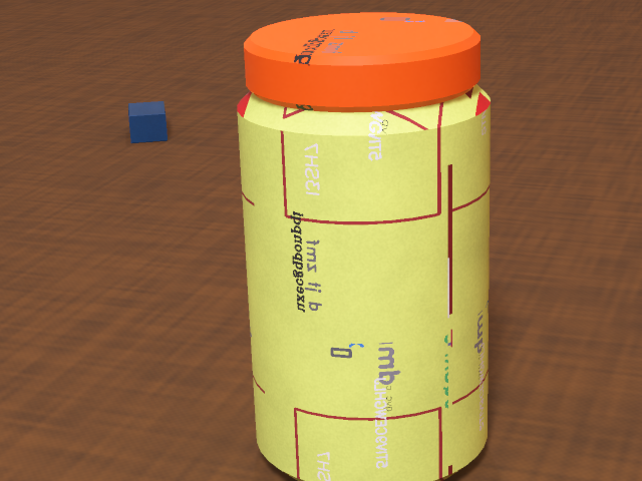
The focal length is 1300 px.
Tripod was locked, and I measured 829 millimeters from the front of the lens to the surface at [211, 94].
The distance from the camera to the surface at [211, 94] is 829 millimeters.
